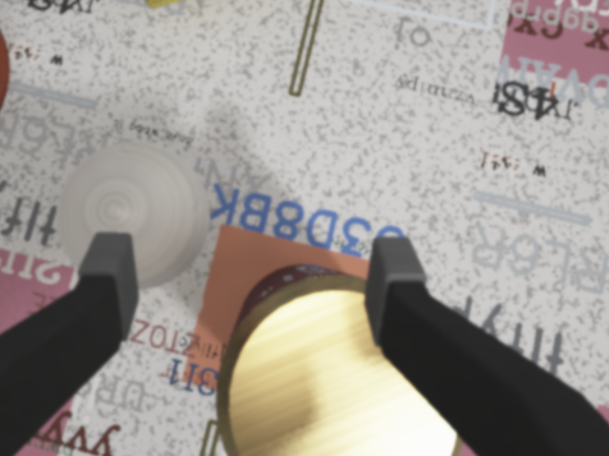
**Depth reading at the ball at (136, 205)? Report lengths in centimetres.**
about 19.2cm

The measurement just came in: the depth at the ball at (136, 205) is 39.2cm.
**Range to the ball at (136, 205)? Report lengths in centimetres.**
39.2cm

